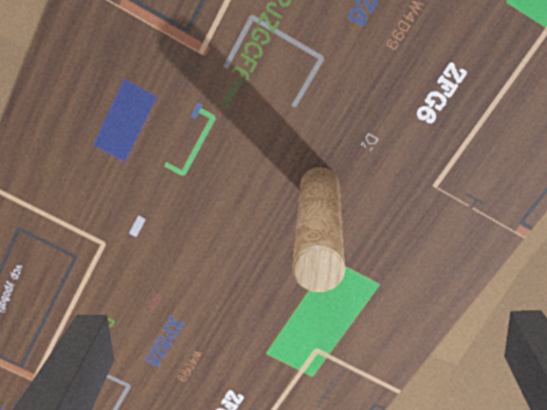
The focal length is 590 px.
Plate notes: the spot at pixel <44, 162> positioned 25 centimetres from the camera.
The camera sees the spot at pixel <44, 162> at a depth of 25 centimetres.
